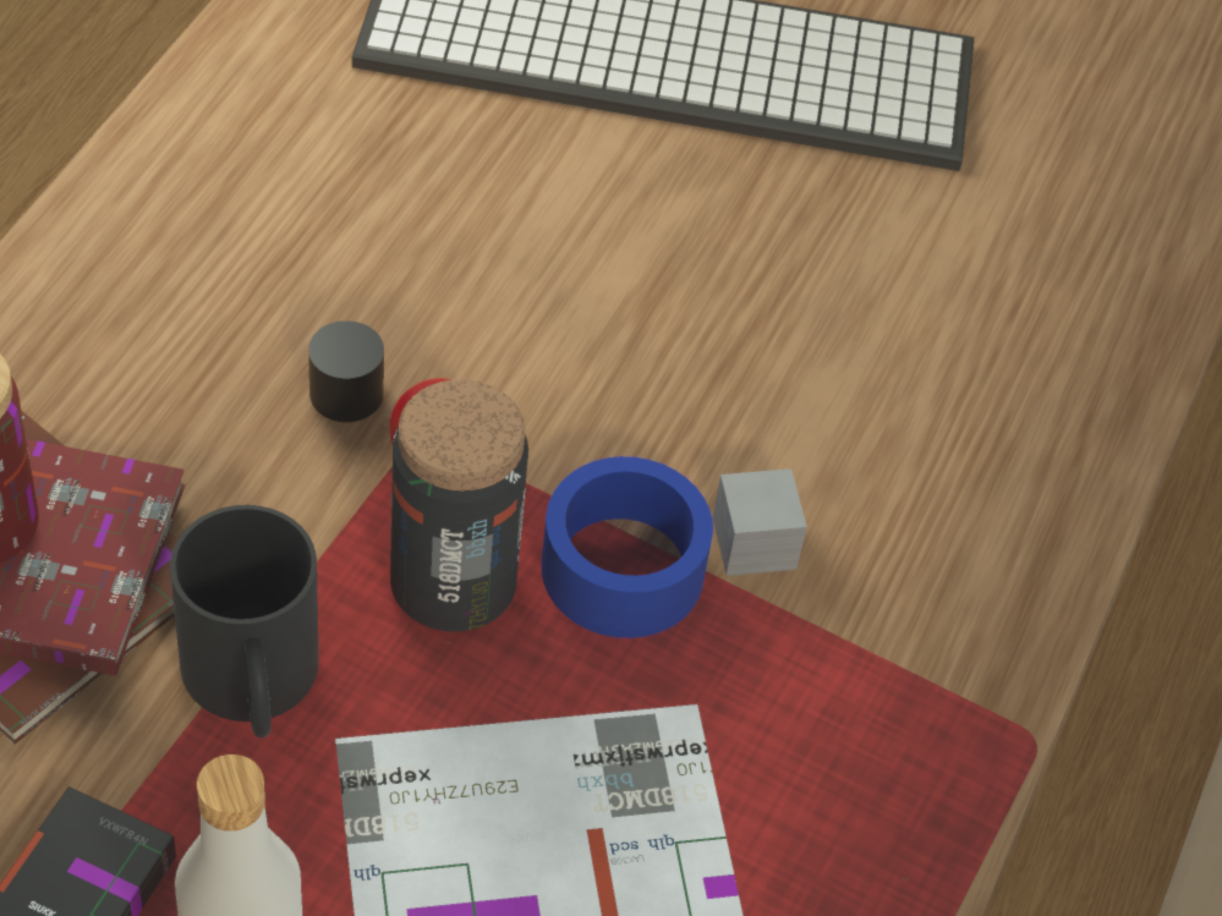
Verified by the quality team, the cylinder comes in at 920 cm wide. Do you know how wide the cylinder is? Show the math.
920 cm can't be right, so I'll go by the picture.
Depth ≈ 149.8 cm
Edge pixels: (310, 371), (383, 371)
Size in the image = 383 − 310 = 73 px
Focal length ≈ 2430 px
Actual size = depth × size in the image ÷ focal length = 149.8 × 73 ÷ 2430 = 4.5 cm
